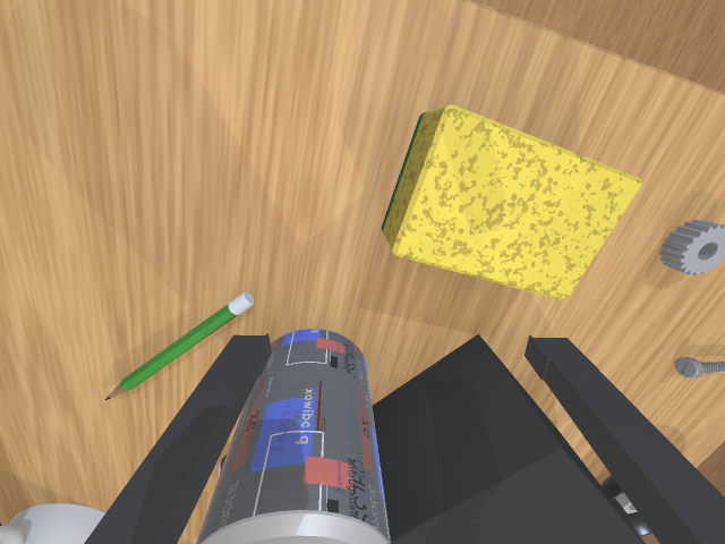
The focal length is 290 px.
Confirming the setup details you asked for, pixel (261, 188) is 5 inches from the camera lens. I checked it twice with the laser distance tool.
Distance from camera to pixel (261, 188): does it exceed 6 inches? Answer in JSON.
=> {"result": false}
